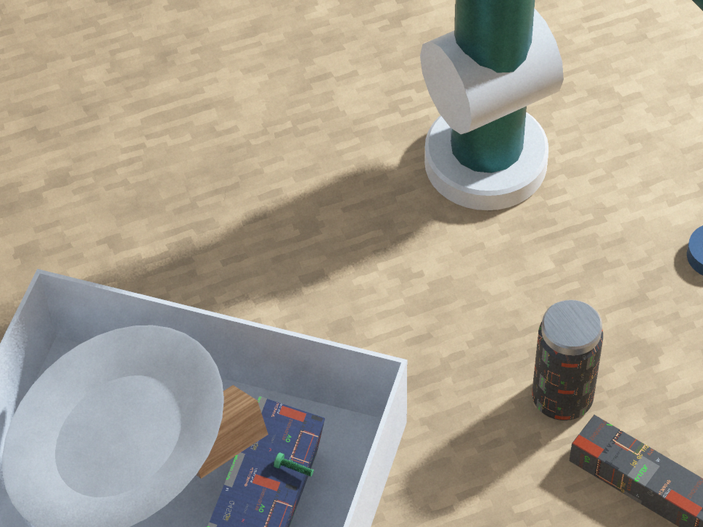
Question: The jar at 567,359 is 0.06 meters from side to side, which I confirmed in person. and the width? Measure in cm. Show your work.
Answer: True span ≈ 6.0 cm (as stated)
Answer: 6.0 cm
